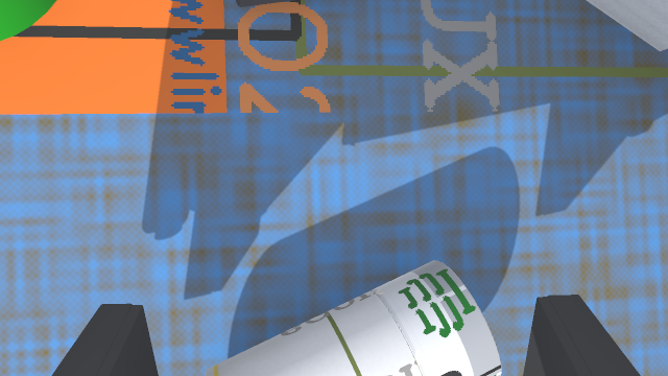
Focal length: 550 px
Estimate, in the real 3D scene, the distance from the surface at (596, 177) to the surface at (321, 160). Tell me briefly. Roughly 2.6 in.
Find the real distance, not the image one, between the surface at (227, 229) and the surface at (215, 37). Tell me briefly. About 1.6 in.
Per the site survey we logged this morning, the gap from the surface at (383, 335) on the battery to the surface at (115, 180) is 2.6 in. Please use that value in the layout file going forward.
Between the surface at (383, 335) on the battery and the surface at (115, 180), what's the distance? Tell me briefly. 2.6 in, as you mentioned.
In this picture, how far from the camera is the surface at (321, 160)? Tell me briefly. 5 in from the camera.
